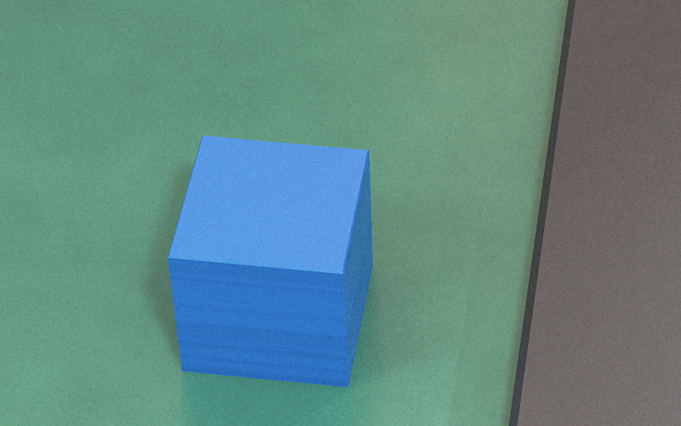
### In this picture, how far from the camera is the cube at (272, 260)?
0.497 m

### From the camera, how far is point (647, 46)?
0.582 m

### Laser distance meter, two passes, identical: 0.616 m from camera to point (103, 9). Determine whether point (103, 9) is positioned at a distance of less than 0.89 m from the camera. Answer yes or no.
yes

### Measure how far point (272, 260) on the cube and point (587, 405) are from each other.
0.076 m

